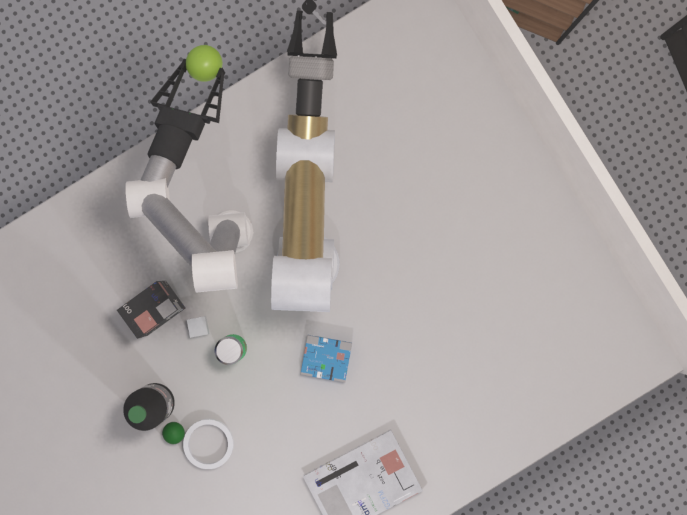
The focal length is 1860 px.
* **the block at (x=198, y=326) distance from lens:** 353 centimeters.
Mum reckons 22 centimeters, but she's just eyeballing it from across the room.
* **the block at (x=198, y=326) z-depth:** 353 centimeters.
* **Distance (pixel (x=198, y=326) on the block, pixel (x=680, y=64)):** 137 centimeters.
